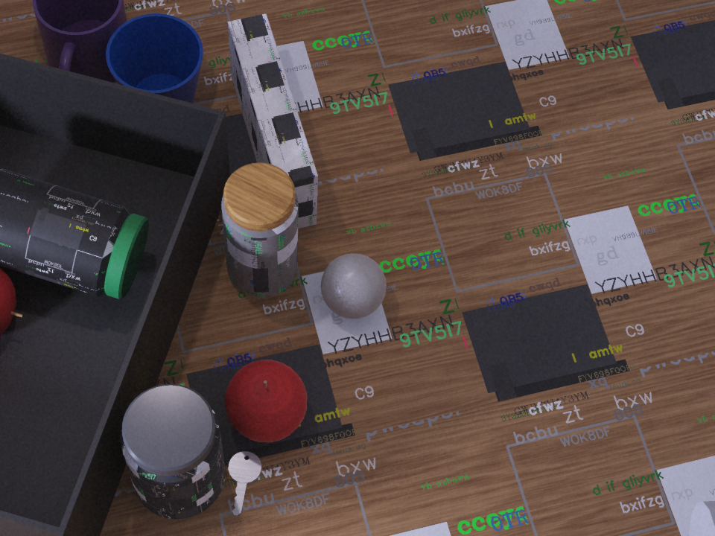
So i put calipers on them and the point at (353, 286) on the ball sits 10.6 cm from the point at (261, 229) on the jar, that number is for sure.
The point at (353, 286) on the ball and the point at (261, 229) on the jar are 10.6 cm apart.
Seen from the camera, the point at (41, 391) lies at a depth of 121.3 cm.
